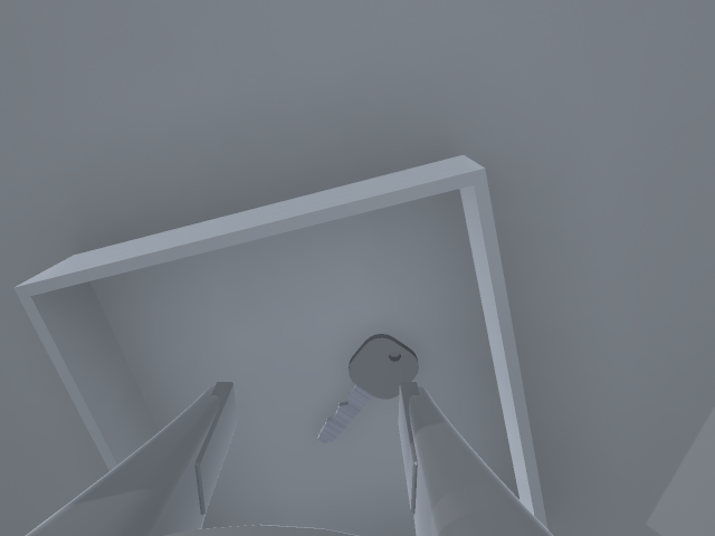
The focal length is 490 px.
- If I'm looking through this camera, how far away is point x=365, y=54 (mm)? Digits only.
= 141
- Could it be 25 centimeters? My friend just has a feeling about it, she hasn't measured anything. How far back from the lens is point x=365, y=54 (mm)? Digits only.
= 141
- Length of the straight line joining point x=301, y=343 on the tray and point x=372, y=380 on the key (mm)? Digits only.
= 27
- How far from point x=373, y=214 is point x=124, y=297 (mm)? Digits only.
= 87
